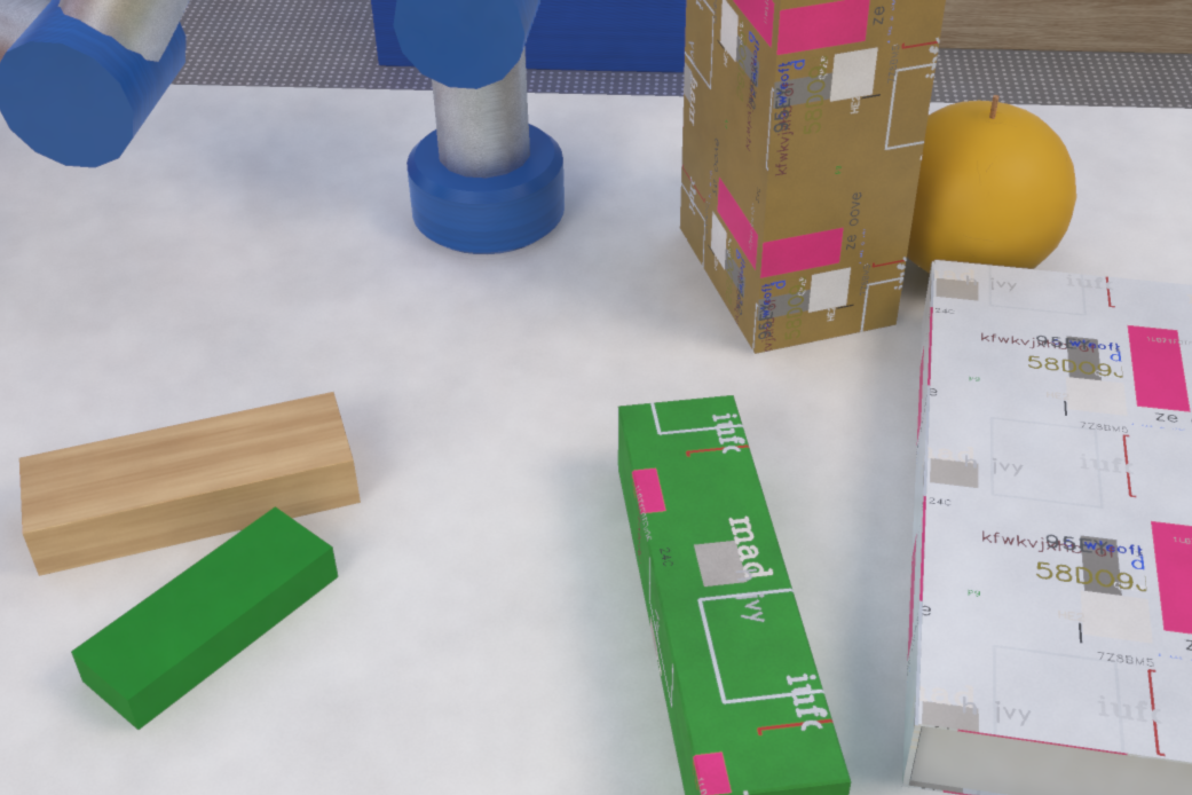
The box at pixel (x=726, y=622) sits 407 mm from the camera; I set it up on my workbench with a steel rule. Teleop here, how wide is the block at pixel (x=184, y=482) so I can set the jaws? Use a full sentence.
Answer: The block at pixel (x=184, y=482) measures 39 mm across.
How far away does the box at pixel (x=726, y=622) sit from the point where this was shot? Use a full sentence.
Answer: The depth of the box at pixel (x=726, y=622) is 407 mm.
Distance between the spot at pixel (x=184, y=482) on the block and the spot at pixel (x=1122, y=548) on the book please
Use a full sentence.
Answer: The spot at pixel (x=184, y=482) on the block and the spot at pixel (x=1122, y=548) on the book are 280 mm apart.
